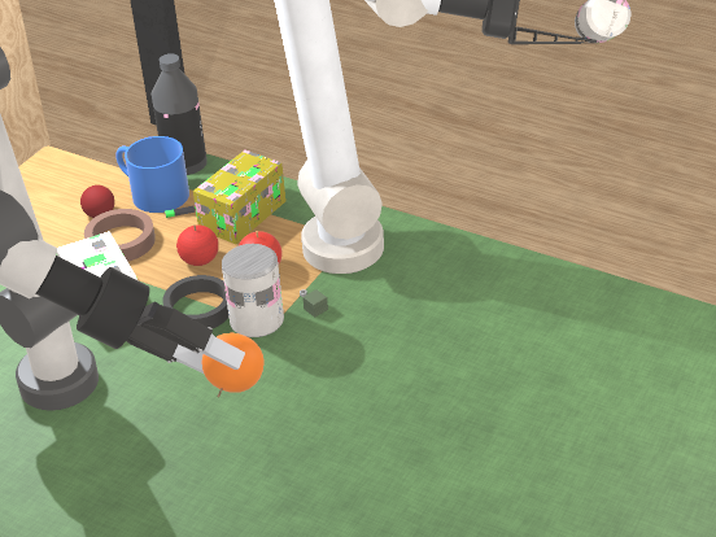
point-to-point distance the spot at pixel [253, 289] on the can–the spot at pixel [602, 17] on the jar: 2 ft
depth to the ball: 6.9 ft
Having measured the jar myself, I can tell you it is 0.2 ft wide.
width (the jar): 0.2 ft
